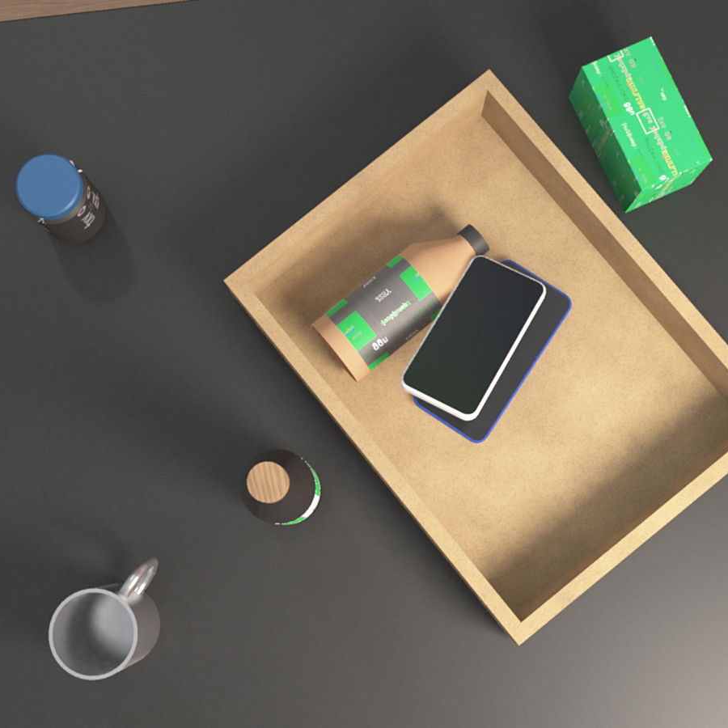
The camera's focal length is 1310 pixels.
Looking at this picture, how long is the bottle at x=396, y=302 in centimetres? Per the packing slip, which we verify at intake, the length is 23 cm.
23
